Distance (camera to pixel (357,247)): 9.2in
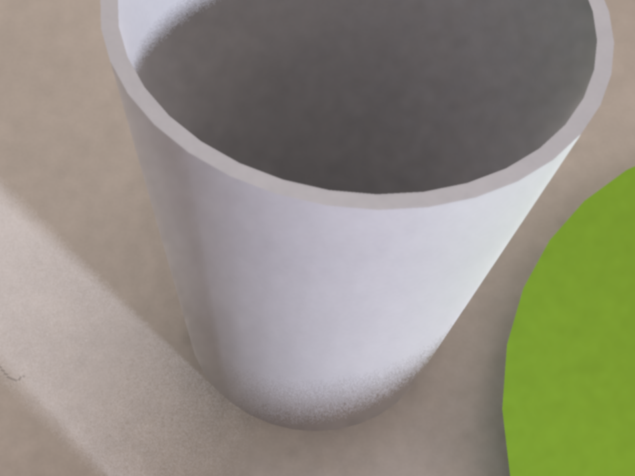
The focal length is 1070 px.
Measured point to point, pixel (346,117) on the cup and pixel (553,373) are 4.2in apart.
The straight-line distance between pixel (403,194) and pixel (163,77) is 4in.
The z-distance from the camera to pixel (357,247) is 9.2in.
